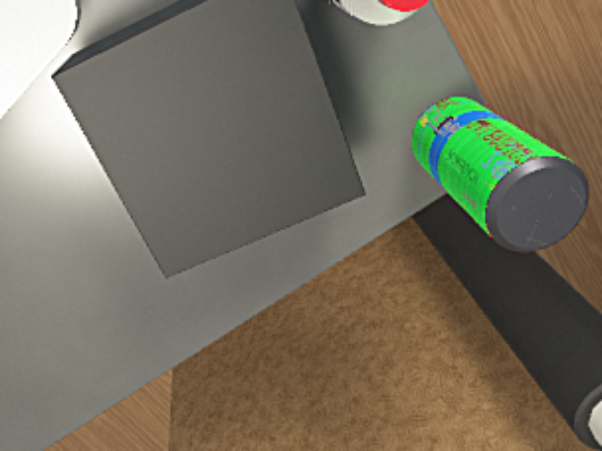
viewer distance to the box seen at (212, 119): 35.8 centimetres
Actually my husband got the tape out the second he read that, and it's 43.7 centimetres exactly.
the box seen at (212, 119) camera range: 43.7 centimetres
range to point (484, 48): 172.7 centimetres
